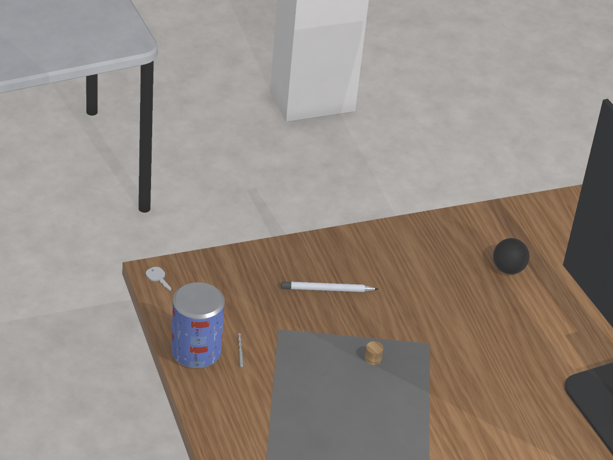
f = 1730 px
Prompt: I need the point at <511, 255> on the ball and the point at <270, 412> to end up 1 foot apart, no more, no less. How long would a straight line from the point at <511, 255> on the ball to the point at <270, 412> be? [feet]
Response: 1.6 feet

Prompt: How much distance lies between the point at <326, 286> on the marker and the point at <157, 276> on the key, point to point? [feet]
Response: 0.9 feet

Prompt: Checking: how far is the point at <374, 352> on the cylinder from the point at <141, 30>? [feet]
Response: 4.7 feet

